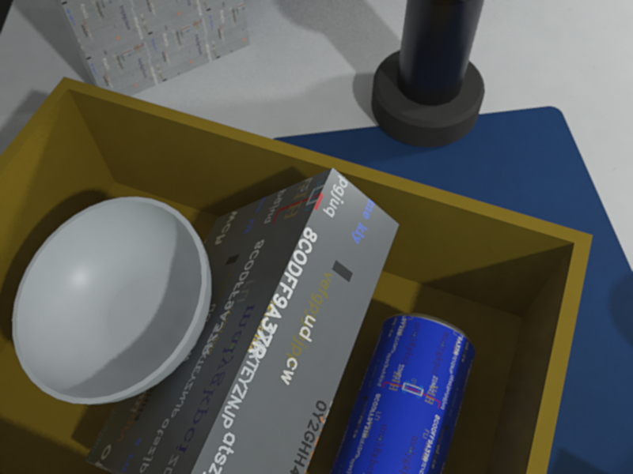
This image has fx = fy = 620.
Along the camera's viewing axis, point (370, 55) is 631 mm out.
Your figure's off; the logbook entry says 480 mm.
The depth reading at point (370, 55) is 480 mm.
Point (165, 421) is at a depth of 258 mm.
